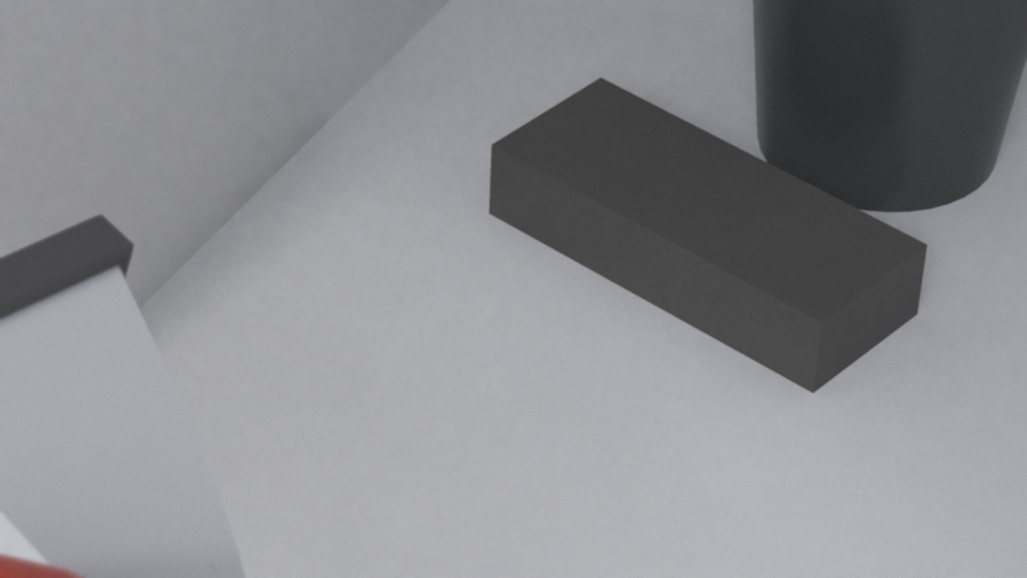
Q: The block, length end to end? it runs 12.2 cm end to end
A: 12.2 cm
